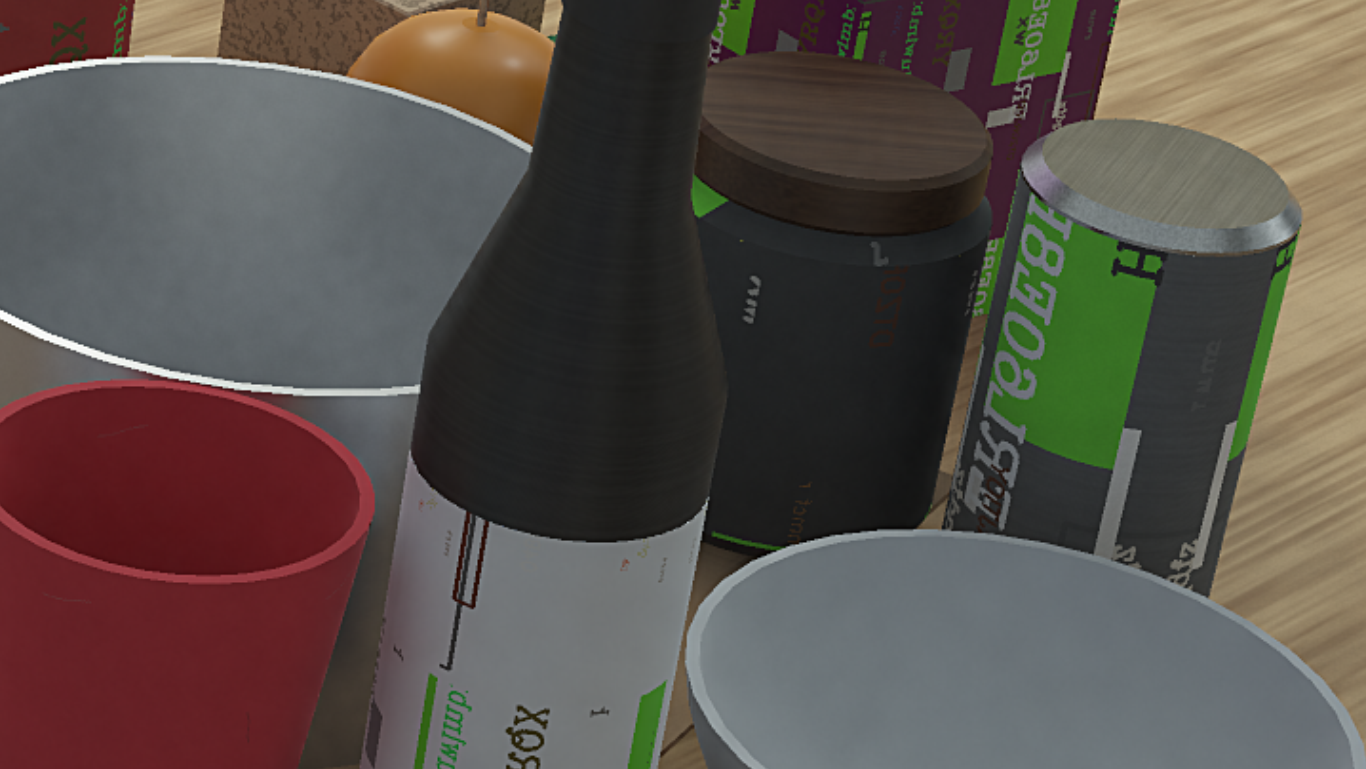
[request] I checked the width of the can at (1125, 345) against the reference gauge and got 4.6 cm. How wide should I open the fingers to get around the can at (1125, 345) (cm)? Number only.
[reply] 4.6
